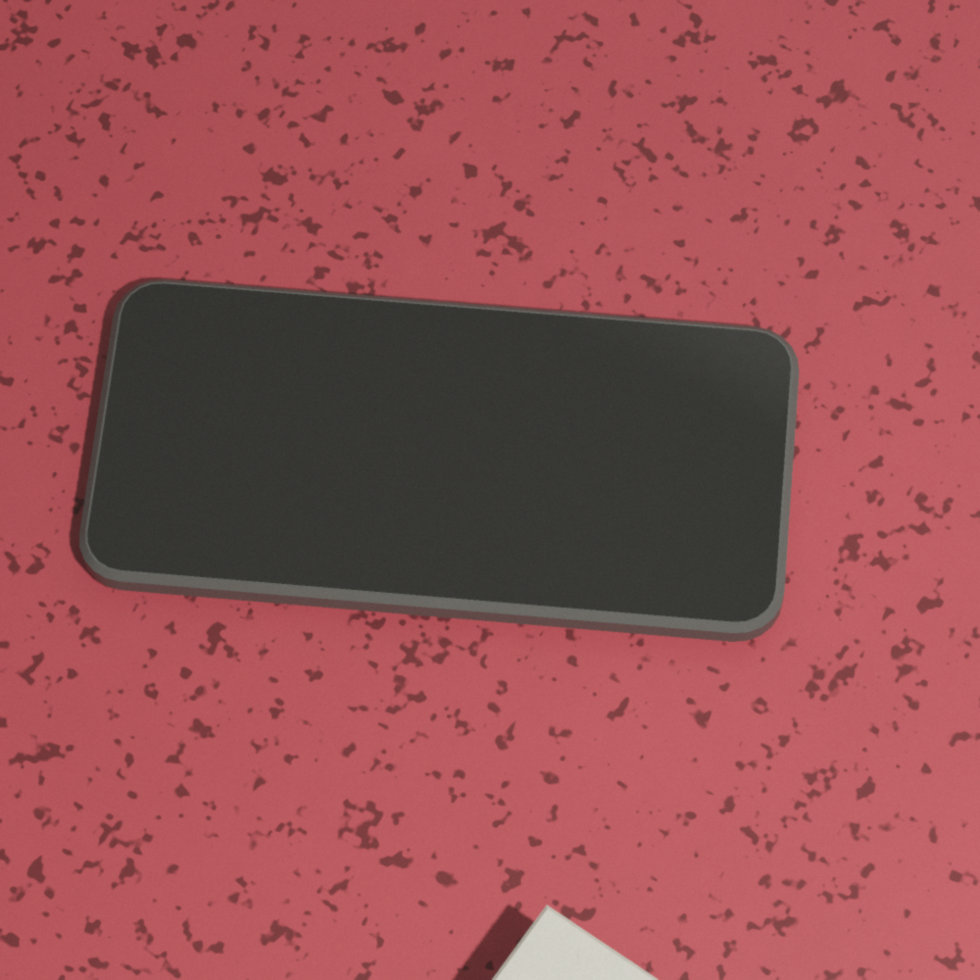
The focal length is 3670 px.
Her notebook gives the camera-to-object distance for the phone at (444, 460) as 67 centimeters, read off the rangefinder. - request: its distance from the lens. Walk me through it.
Depth ≈ 67.0 cm (your figure)
Answer: 67.0 cm
